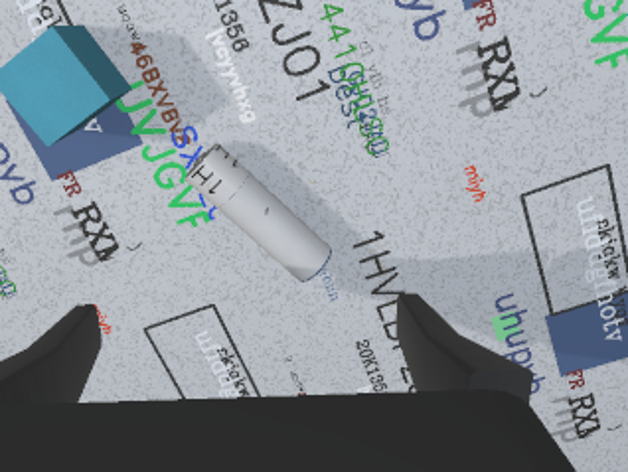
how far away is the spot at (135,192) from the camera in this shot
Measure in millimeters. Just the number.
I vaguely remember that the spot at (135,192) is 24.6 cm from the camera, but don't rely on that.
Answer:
225
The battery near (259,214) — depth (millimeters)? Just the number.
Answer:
211
